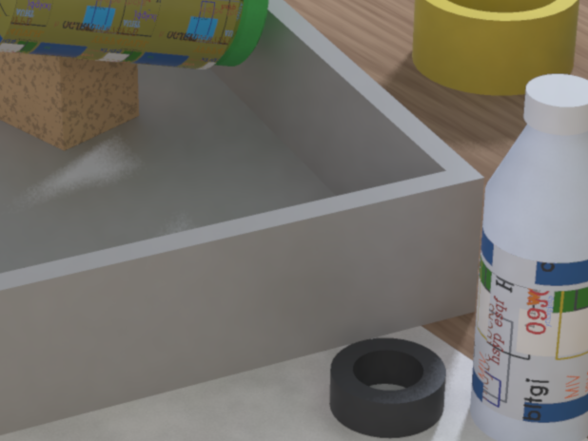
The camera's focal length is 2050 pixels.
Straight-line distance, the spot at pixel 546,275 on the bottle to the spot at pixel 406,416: 9.7 centimeters.
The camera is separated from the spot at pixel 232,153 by 113 centimeters.
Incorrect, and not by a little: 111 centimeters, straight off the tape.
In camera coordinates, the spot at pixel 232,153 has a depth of 111 centimeters.
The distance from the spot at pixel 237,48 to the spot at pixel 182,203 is 8.7 centimeters.
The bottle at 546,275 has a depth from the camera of 84.2 centimeters.
